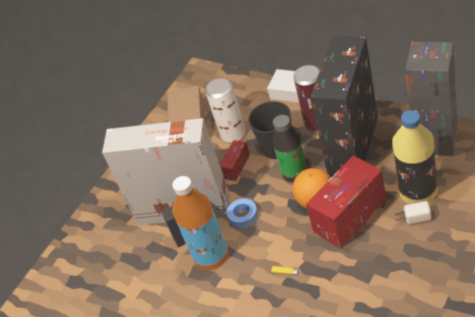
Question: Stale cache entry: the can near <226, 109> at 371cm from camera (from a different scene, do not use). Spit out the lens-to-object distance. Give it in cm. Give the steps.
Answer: True size ≈ 4.9 cm
Endpoints: (213, 114), (237, 106)
Apparent size = √((237 - 213)² + (114 - 106)²) = 25 px
Focal length ≈ 900 px
Distance from the camera = focal length × true size / apparent size = 900 × 4.9 / 25 = 176.4 cm
